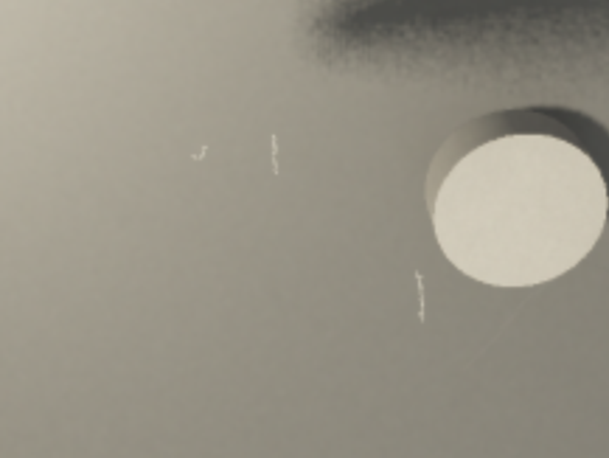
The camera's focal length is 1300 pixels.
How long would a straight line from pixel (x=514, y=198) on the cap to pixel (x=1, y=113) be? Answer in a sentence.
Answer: Between pixel (x=514, y=198) on the cap and pixel (x=1, y=113), the distance is 4.2 in.
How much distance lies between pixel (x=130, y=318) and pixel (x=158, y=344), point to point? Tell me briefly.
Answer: As the crow flies, pixel (x=130, y=318) to pixel (x=158, y=344) is 0.4 in.
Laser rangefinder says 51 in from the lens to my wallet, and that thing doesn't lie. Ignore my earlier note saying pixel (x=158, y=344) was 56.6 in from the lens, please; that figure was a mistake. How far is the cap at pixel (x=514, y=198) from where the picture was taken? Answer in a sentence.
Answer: Measured from the camera, the cap at pixel (x=514, y=198) is 10.5 in away.
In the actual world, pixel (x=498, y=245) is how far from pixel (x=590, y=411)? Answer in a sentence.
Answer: The vector from pixel (x=498, y=245) to pixel (x=590, y=411) has a length of 2.3 in.
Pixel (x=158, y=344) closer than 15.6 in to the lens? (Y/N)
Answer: Y.
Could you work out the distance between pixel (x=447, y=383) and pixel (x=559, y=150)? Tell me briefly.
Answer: As the crow flies, pixel (x=447, y=383) to pixel (x=559, y=150) is 2.7 in.
